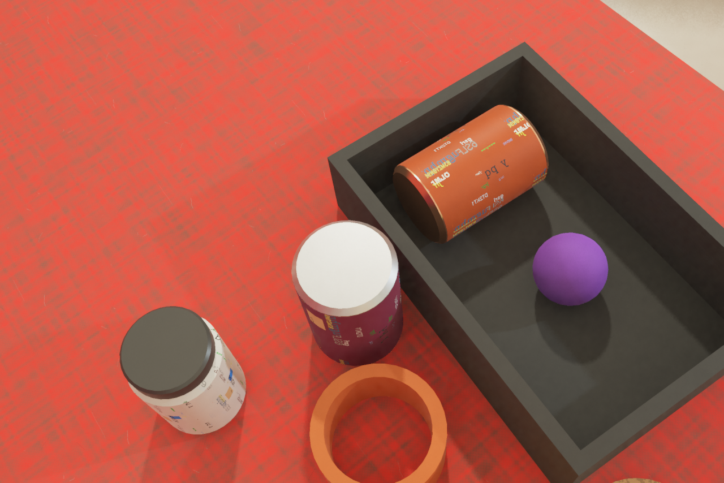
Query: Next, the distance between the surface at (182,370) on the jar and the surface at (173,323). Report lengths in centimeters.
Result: 3.5 cm or so.
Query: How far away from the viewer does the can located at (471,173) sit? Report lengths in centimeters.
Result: Maybe 59.1 cm.
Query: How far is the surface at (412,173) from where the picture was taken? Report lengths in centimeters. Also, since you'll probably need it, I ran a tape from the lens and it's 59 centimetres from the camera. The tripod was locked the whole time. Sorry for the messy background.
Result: The answer is 59 cm.
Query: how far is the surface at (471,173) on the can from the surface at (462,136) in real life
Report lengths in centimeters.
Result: Straight line: 3.6 cm.
